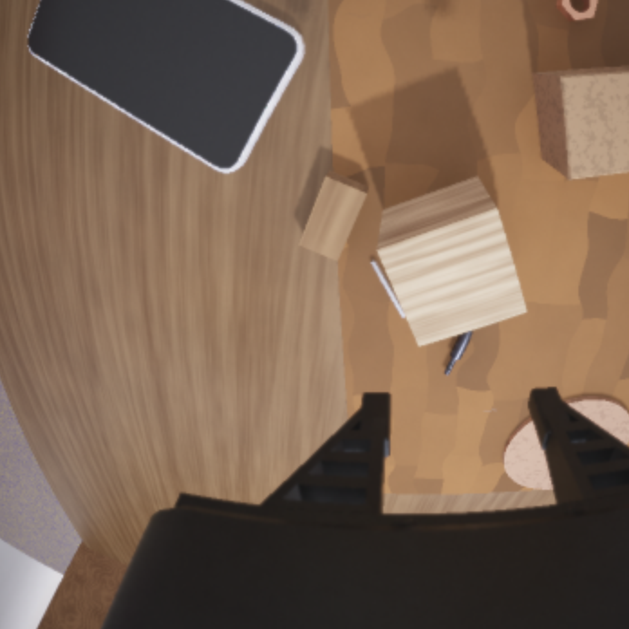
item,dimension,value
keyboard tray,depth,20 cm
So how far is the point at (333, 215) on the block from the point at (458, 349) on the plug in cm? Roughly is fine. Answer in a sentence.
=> It's about 10 cm.
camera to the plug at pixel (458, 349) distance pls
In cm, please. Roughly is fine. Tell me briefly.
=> 23 cm, roughly.
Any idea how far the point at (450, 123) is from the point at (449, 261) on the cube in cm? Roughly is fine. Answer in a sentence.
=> I get 7 cm.
